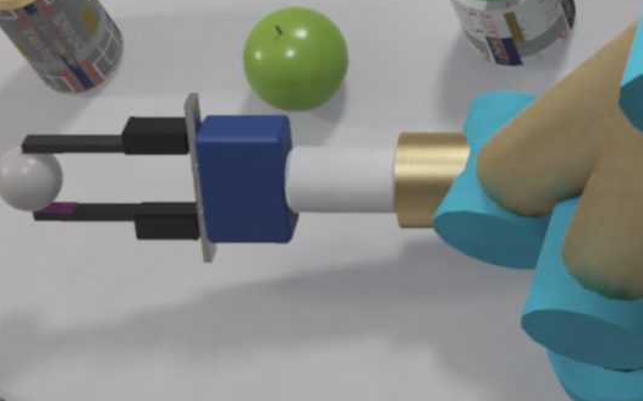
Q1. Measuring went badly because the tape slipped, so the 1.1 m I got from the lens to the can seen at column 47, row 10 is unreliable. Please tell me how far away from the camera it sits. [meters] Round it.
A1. 1.4

